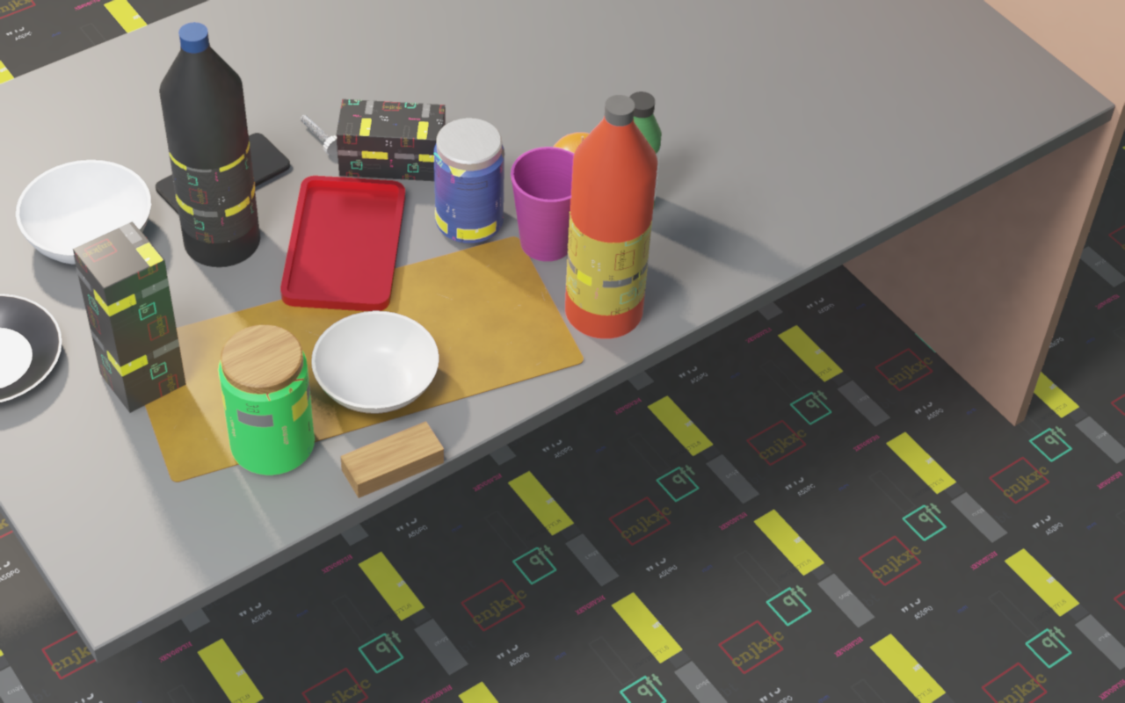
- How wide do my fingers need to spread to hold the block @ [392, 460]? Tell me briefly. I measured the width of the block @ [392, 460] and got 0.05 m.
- 0.05 m wide.
